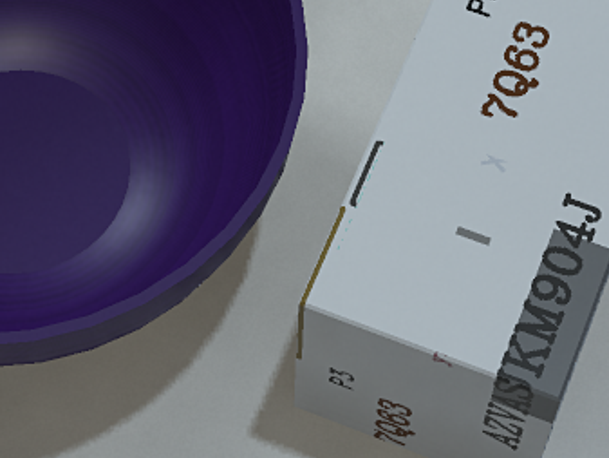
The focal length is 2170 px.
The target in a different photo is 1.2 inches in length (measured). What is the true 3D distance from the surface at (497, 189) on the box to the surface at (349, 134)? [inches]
approximately 3.7 inches
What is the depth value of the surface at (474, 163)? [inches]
approximately 21.3 inches
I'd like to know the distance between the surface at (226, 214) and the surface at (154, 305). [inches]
approximately 2.2 inches
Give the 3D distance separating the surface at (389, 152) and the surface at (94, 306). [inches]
approximately 3.8 inches
